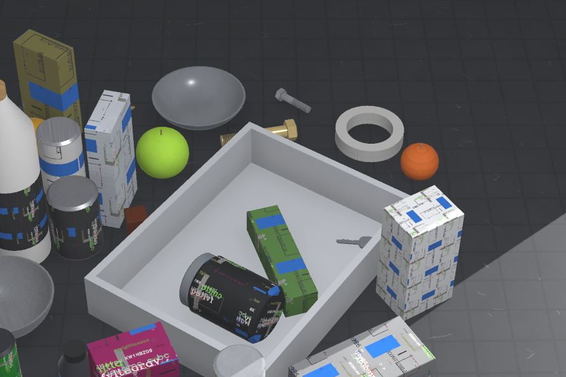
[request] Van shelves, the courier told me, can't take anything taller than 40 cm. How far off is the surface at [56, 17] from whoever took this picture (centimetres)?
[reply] 248 cm
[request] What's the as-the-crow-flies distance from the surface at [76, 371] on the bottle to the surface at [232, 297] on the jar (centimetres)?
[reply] 24 cm
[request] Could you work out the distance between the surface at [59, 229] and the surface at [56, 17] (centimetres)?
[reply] 60 cm
